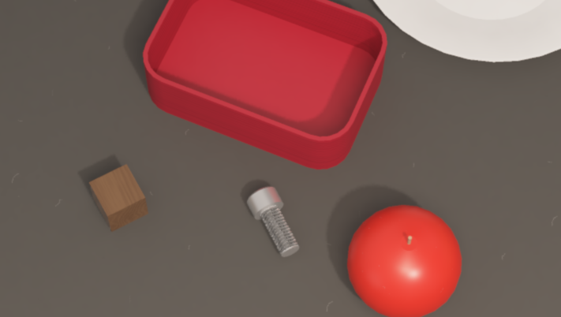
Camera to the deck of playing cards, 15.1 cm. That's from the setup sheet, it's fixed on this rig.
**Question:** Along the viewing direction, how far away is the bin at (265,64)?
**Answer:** Depth: 118.2 cm.

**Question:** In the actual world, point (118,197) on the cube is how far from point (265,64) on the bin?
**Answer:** It's about 17.4 cm.

